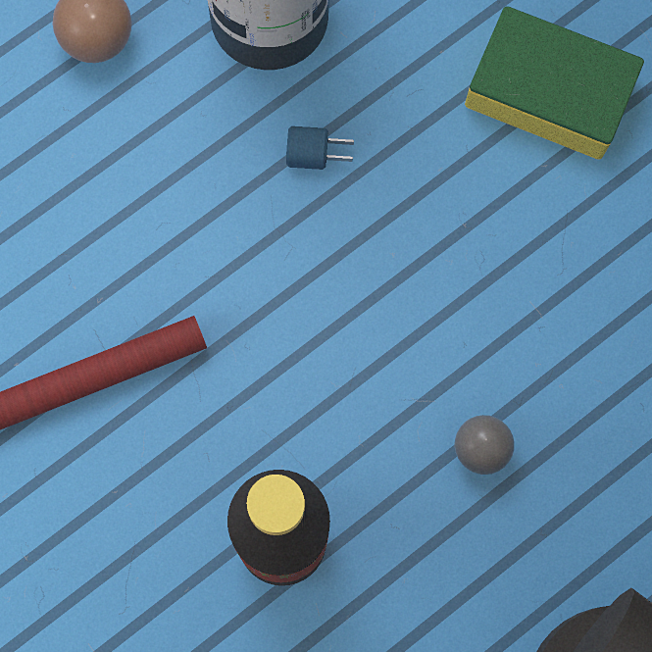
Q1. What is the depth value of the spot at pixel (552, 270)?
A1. 101.1 cm

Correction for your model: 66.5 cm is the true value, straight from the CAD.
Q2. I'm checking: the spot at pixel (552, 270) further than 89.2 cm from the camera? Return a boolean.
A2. false

